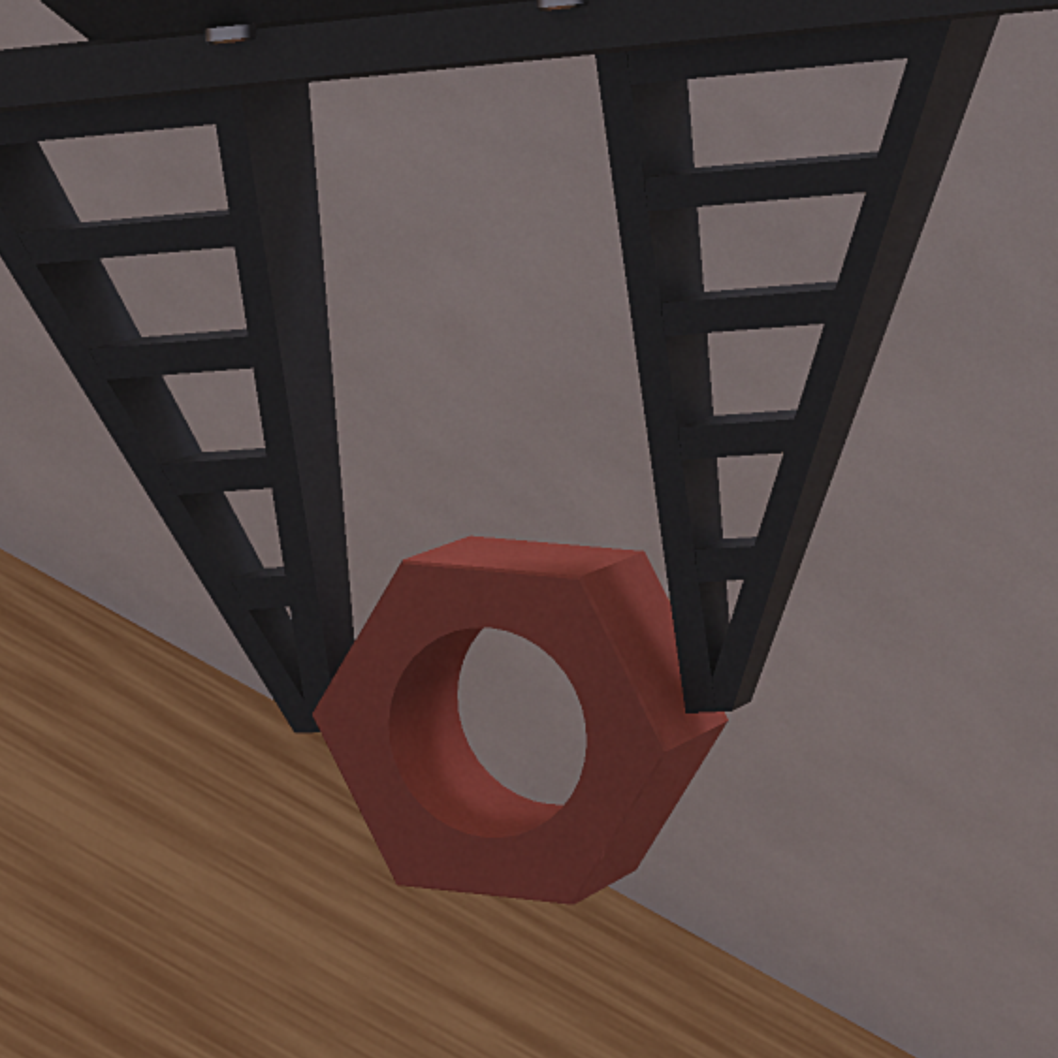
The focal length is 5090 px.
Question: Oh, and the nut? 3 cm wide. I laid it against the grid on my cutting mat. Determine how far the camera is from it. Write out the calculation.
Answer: Actual span = 3.0 cm, as given
Edge pixels: (355, 797), (674, 640)
Span in the image = √((674 - 355)² + (797 - 640)²) = 356 px
Distance from the camera = focal length · actual span / span in the image = 5090 · 3.0 / 356 = 42.9 cm
